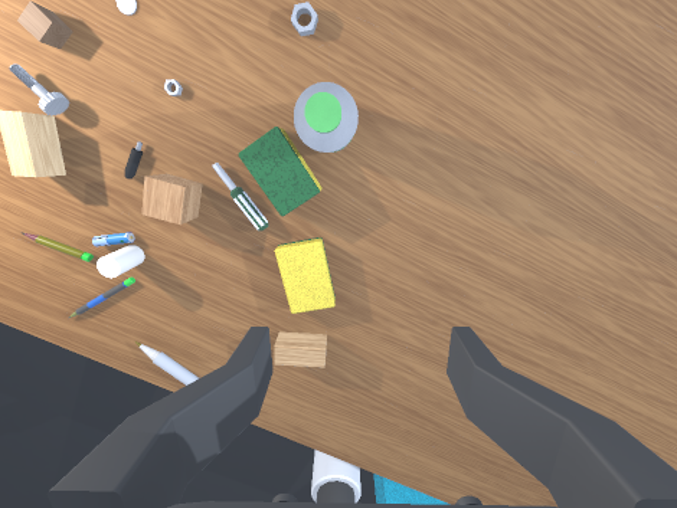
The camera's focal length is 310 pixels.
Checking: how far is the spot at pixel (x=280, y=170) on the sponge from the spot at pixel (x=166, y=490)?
Close to 0.318 meters.
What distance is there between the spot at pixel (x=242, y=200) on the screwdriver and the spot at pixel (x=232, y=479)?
Roughly 1.968 meters.
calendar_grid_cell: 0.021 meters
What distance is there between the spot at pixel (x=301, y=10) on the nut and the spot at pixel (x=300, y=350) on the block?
My estimate is 0.417 meters.
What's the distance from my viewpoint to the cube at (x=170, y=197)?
About 0.362 meters.
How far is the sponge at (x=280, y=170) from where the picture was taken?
0.356 meters.
